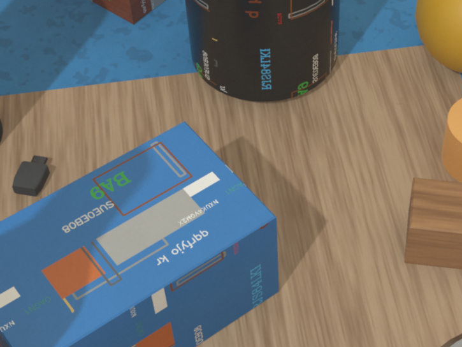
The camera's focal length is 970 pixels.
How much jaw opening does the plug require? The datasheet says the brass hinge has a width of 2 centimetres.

1.6 centimetres

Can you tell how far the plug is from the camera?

52.4 centimetres

